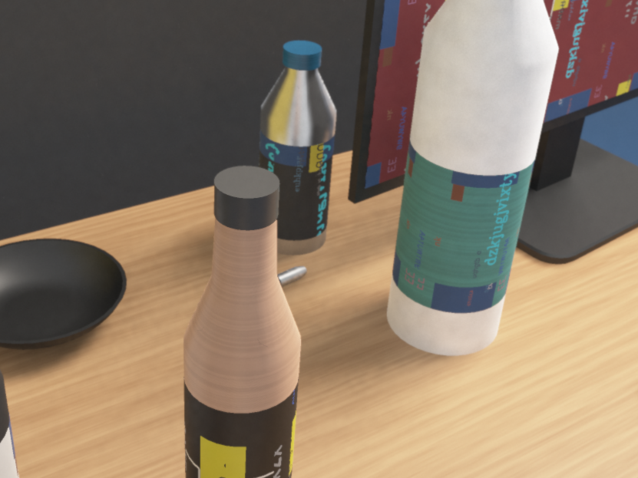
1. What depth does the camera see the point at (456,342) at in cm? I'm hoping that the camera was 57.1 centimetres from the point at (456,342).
Depth: 68 centimeters.
